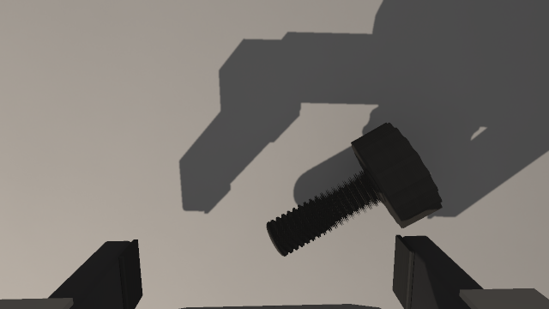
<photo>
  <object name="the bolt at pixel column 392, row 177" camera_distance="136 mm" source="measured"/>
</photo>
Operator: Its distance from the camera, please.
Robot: 136 mm
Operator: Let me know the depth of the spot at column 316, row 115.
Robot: about 172 mm
